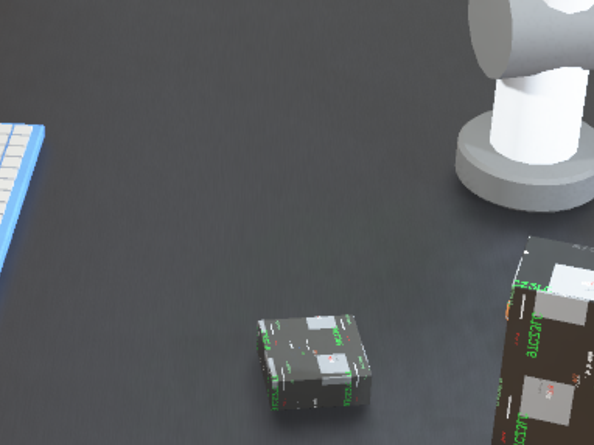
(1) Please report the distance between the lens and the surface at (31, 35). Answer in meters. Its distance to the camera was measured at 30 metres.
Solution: It looks closer to 1.86 metres, so I'd double-check that 30 metres.
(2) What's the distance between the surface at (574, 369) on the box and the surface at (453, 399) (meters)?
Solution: Around 0.16 metres
